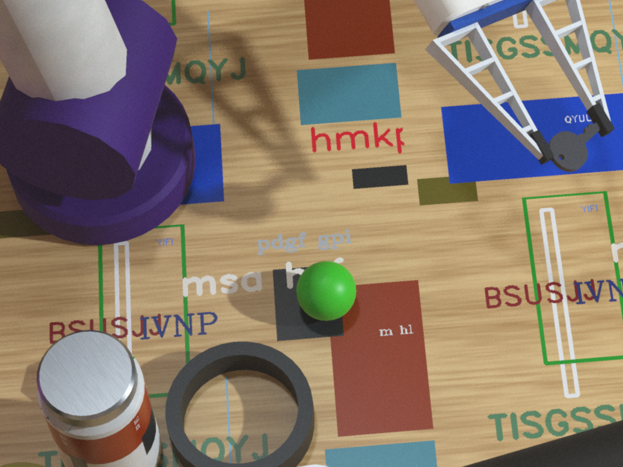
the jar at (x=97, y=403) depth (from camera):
118 centimetres
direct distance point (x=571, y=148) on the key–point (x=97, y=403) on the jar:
33 centimetres
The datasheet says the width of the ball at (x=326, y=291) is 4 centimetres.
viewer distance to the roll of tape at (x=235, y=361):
135 centimetres
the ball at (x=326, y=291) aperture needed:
4 centimetres
